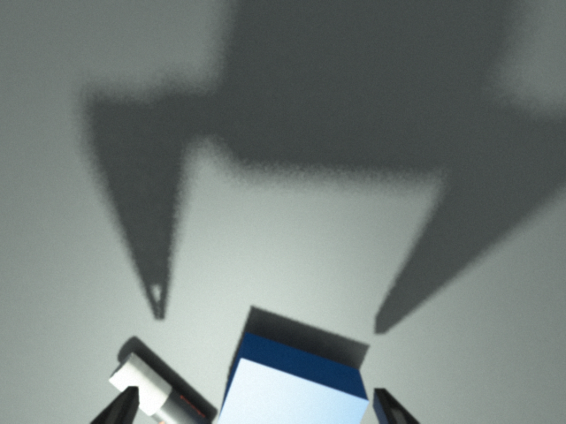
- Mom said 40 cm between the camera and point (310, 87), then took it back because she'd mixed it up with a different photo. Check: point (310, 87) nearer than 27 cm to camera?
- Yes.
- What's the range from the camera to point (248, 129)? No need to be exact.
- Close to 17 cm.
